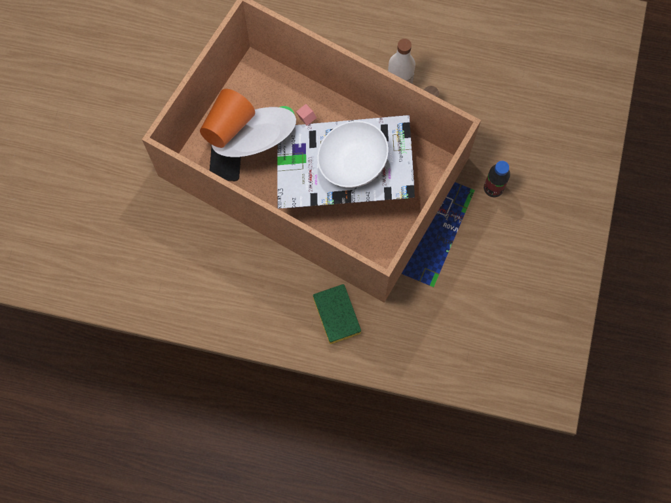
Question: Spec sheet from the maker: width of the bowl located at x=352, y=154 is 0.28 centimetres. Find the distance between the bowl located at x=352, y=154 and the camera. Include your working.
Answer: 0.28 centimetres can't be right, so I'll go by the picture.
Physical span: about 15.1 cm
Opposite edges: (318, 154), (387, 154)
Span in the image = 387 - 318 = 69 px
Focal length: about 1070 px
Distance from the camera = focal length * physical span / span in the image = 1070 * 15.1 / 69 = 234.2 cm
